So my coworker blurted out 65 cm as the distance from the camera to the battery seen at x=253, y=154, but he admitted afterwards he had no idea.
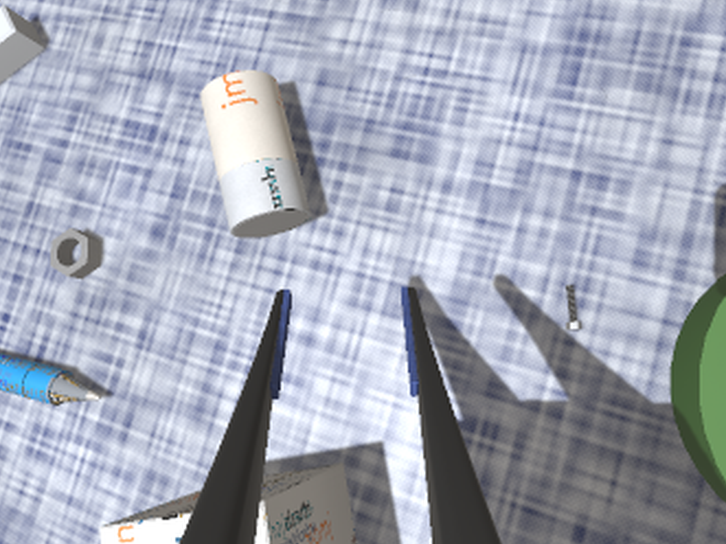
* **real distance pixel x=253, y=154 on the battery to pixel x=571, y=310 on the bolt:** 13.3 cm
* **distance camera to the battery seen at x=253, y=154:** 26 cm
